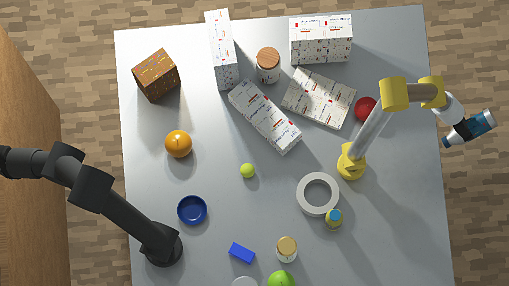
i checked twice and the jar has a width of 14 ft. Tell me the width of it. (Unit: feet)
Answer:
Roughly 0.2 ft. The 14 ft figure must have the wrong number or unit.
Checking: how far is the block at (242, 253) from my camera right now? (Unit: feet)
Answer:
It's roughly 10.7 ft from the lens.
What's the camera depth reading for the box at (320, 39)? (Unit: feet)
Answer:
Roughly 10.4 ft.
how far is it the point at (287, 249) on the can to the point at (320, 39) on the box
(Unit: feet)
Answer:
I'd say 1.8 ft.
